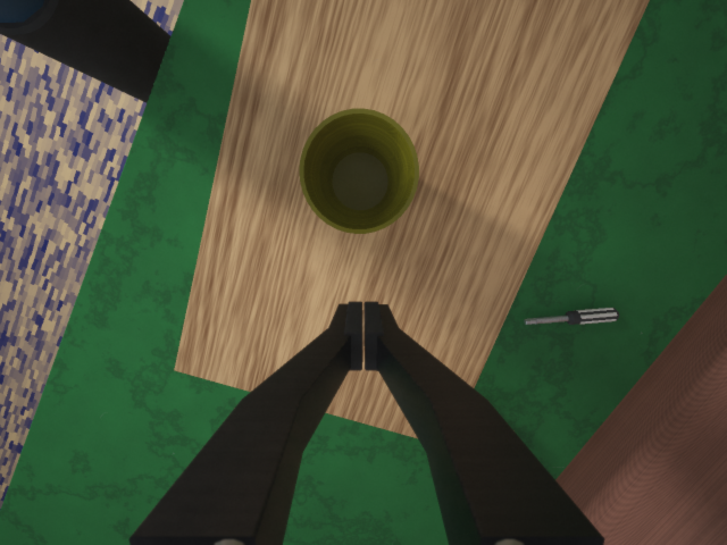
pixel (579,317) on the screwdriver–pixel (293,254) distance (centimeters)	28.4
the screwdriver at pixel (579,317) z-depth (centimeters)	29.3
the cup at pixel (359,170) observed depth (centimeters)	27.1
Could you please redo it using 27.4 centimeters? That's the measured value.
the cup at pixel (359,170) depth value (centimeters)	27.4
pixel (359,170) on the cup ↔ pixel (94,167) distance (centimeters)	106
